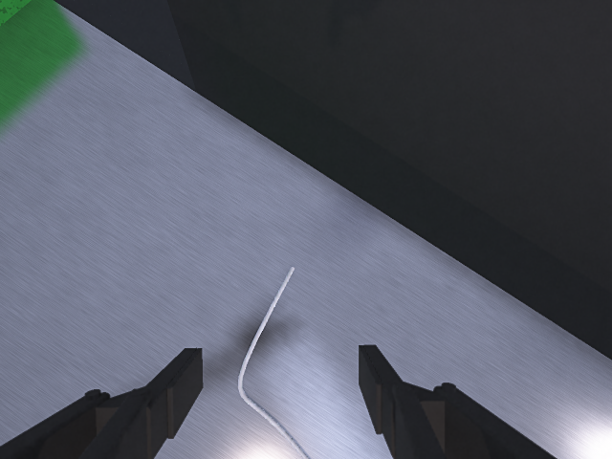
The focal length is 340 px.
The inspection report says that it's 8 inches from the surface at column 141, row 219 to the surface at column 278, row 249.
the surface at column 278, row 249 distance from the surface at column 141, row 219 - 8 inches.
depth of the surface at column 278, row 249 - 20 inches.
